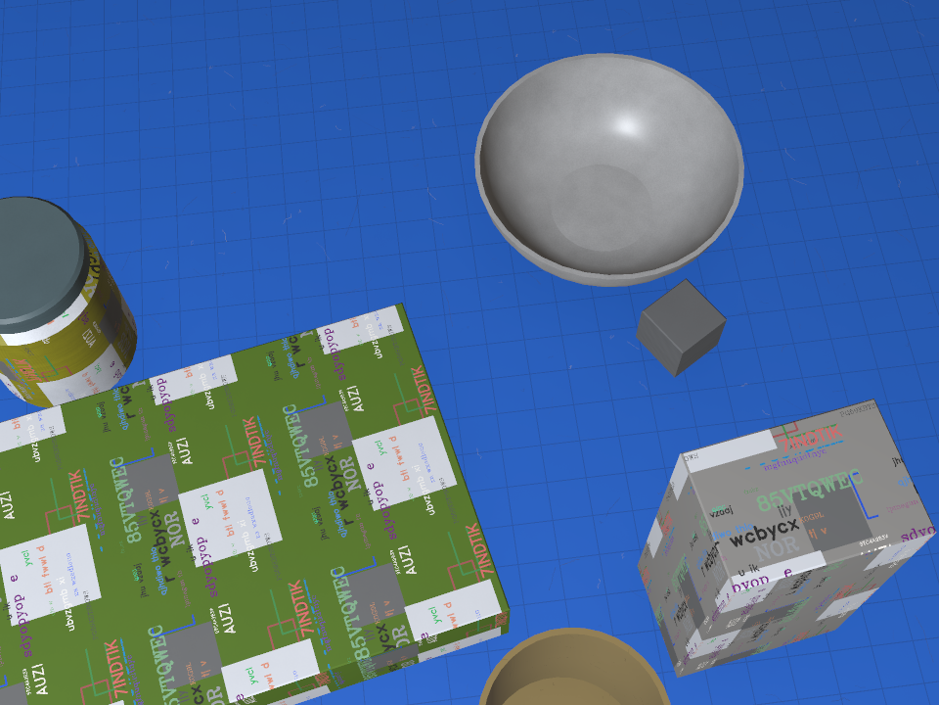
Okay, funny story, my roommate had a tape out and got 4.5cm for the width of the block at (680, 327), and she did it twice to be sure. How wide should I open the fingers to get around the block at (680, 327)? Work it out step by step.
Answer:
True size ≈ 4.5 cm (from the question)
So the width is 4.5 cm.
